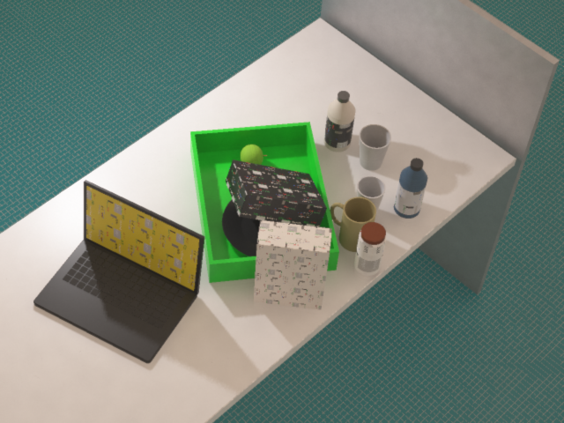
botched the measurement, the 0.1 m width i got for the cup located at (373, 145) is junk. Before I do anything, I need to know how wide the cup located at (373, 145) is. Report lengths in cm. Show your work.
Distance ≈ 287.9 cm
Opposite edges: (359, 147), (388, 147)
Size in the image = 388 - 359 = 29 px
Focal length ≈ 1180 px
True size = distance · size in the image / focal length = 287.9 · 29 / 1180 = 7.1 cm
